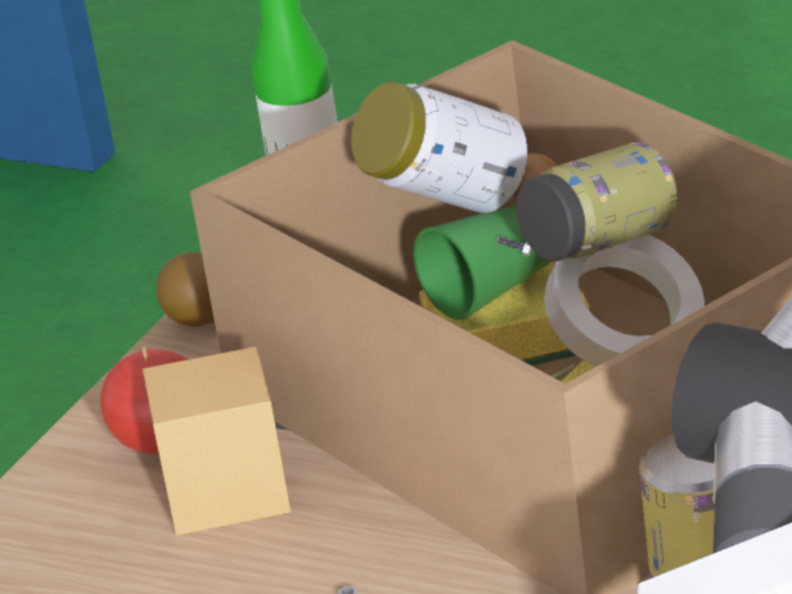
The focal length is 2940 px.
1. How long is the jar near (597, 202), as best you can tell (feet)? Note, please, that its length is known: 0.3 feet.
0.3 feet, going by the figure you gave.
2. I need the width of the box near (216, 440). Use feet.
0.2 feet
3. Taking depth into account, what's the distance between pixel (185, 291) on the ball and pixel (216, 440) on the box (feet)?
I get 0.7 feet.
